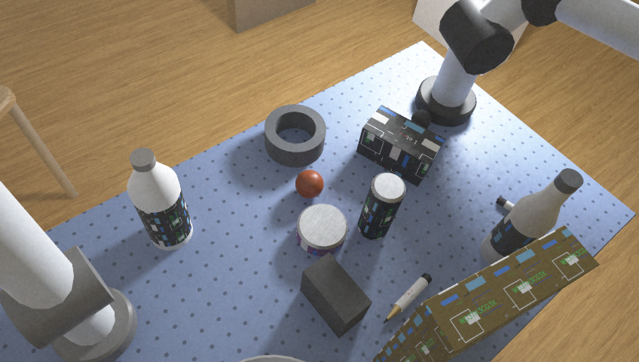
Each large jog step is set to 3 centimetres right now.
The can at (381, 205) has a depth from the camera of 66.9 centimetres.
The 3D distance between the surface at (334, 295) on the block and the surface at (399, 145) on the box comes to 30.3 centimetres.
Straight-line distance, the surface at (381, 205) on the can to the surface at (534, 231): 22.2 centimetres.
